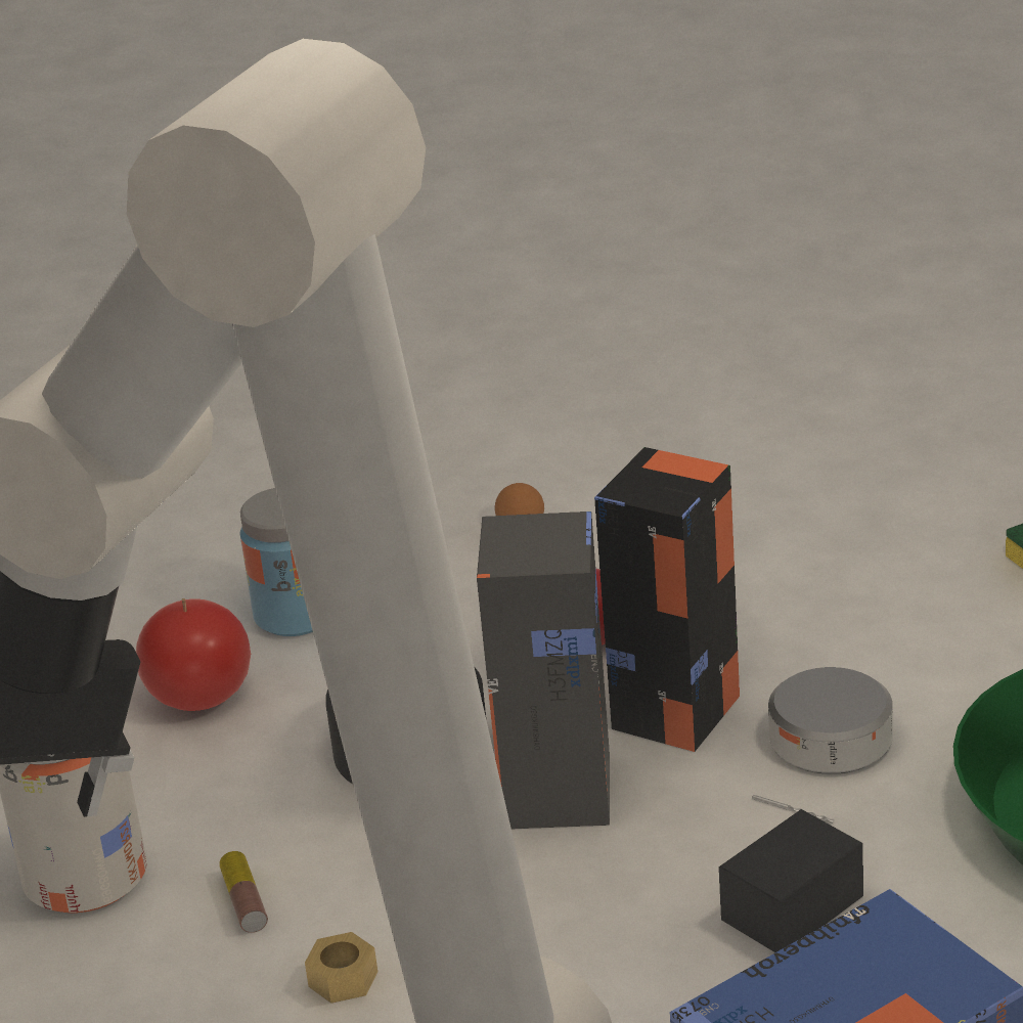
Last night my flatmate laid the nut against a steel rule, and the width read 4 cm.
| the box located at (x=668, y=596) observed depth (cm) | 154 |
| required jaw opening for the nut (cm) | 4 |
